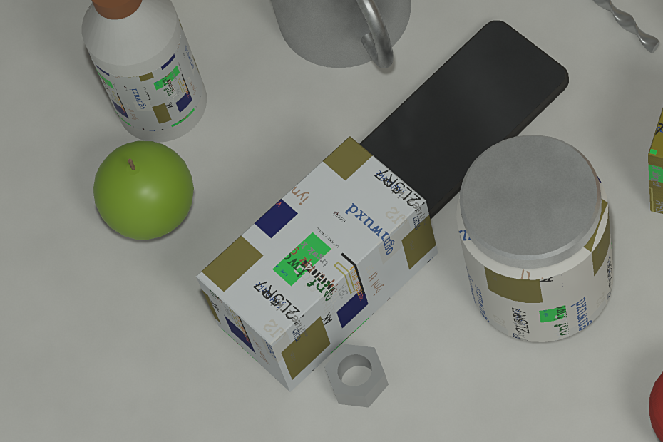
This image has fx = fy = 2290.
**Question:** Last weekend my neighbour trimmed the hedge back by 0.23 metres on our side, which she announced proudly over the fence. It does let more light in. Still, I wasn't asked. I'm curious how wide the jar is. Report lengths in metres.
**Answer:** 0.08 metres.

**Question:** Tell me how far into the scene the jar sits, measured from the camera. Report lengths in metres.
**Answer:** 1.28 metres.

